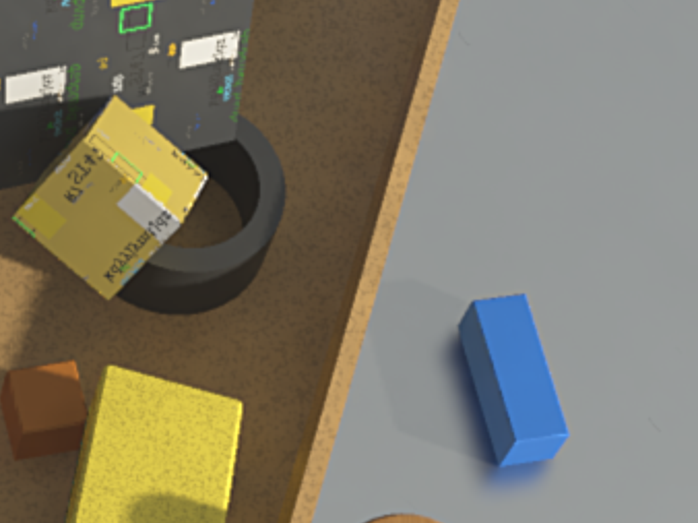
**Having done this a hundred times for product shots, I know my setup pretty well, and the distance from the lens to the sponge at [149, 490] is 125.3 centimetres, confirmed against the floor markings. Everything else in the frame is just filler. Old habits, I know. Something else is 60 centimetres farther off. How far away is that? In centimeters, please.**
185.3

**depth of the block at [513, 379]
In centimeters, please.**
139.8

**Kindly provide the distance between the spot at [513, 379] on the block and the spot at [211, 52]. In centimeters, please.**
23.9

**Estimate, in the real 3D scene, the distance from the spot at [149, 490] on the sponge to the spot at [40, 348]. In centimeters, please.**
15.5

